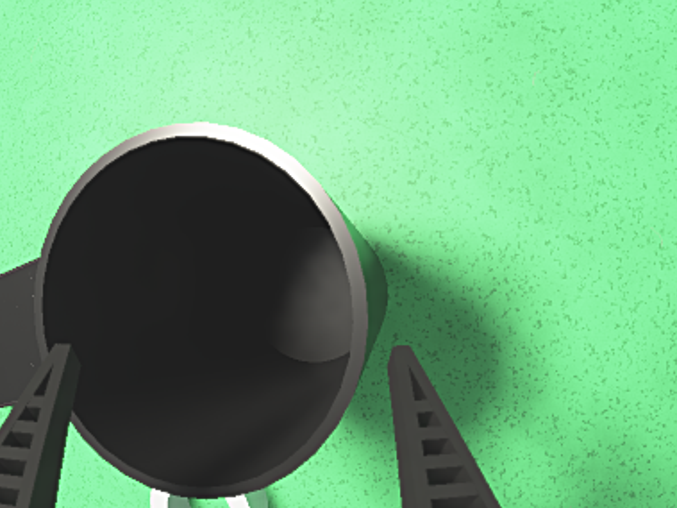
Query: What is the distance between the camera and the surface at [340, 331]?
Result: The depth is 228 mm.
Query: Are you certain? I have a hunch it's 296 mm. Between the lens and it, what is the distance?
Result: Somewhere near 228 mm.
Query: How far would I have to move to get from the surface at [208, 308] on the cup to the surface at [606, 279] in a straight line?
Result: About 153 mm apart.
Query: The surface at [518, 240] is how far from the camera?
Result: 217 mm, roughly.
